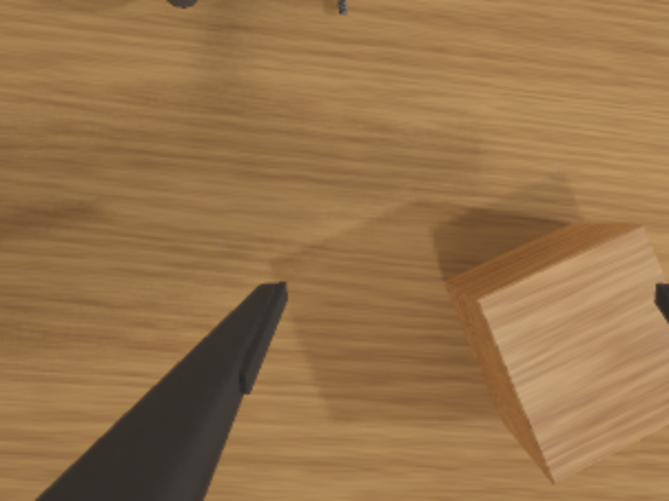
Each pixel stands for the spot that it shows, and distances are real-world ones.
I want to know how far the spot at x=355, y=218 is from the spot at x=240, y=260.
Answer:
50 millimetres
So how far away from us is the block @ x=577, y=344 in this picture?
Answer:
202 millimetres
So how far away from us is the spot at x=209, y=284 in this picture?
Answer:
266 millimetres
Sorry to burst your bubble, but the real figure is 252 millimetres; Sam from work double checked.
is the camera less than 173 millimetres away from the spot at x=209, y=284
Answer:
No
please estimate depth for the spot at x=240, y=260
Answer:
251 millimetres
